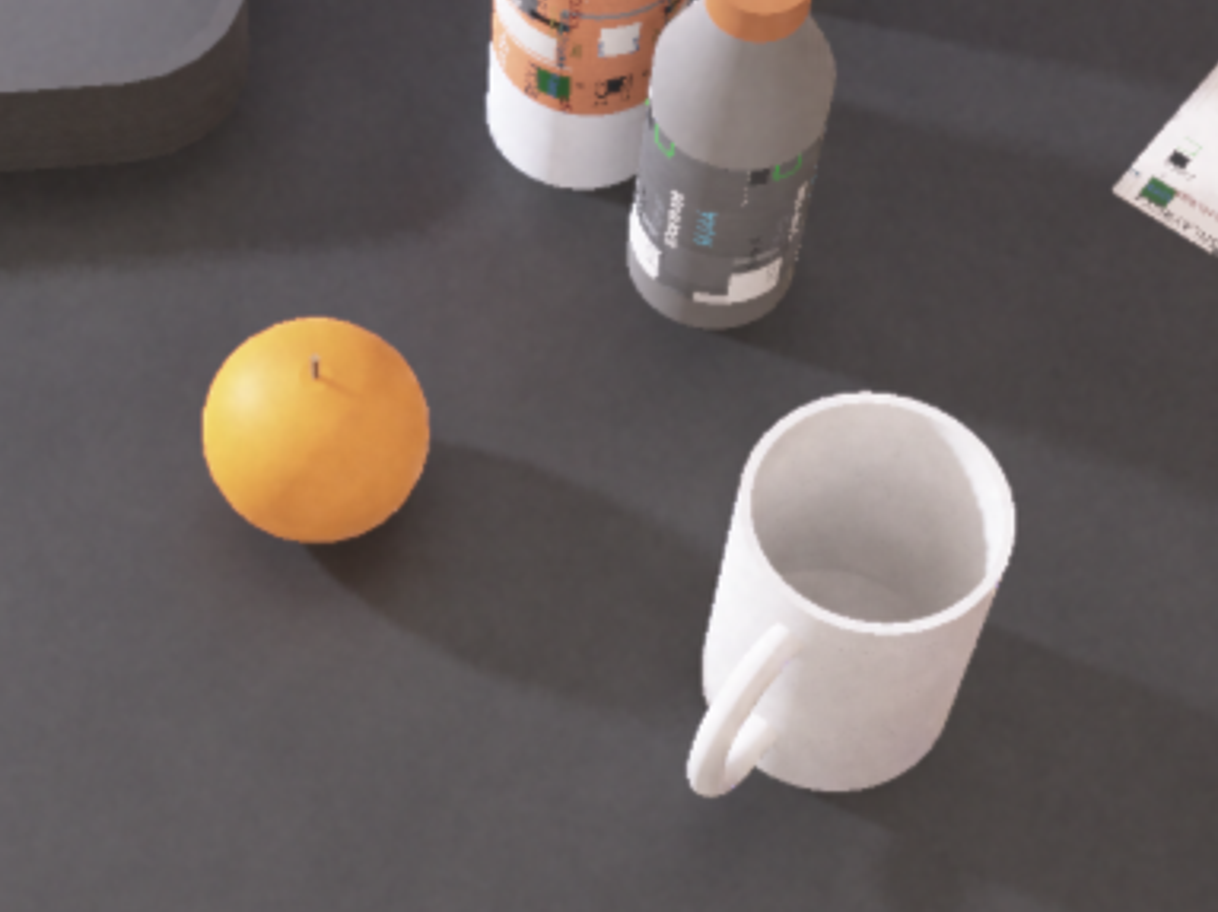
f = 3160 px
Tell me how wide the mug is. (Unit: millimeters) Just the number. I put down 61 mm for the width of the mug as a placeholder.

72

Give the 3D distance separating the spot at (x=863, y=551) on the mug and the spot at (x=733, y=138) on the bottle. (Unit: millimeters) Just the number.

130

